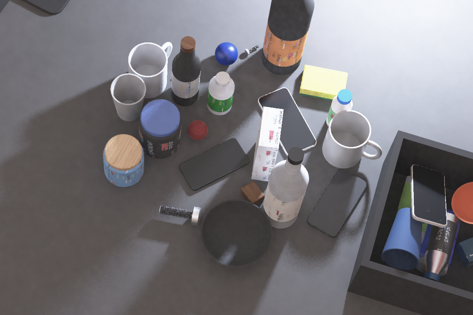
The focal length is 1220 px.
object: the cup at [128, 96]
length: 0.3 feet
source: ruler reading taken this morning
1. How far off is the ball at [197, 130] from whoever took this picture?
7.3 feet
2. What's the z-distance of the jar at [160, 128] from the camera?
7 feet
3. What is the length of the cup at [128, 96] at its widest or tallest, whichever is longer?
0.3 feet
